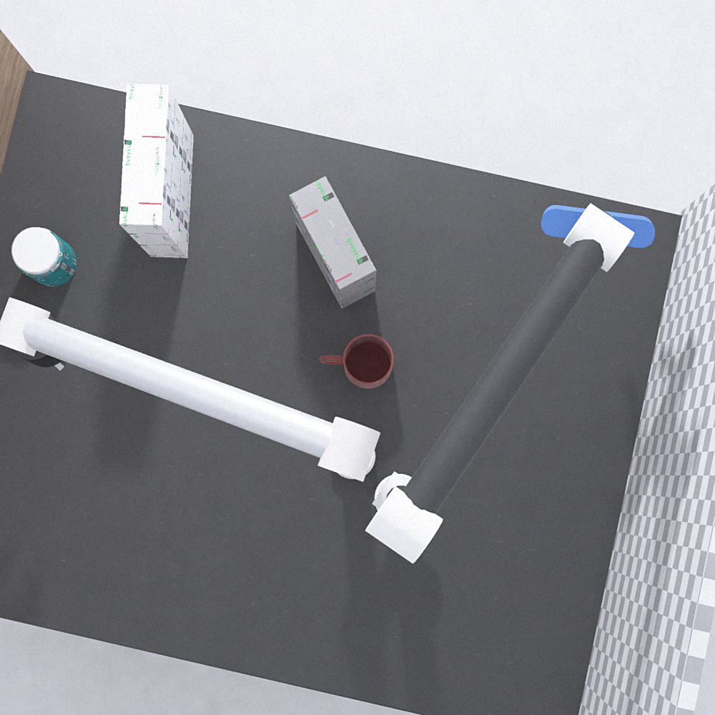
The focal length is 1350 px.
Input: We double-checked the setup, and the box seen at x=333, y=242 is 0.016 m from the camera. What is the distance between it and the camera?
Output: That 0.016 m doesn't fit this picture. I'd estimate 1.92 m.
